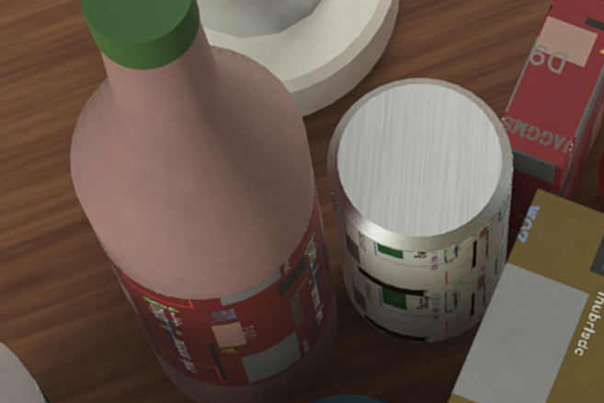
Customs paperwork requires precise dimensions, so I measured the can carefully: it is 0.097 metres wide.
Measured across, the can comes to 0.097 metres.
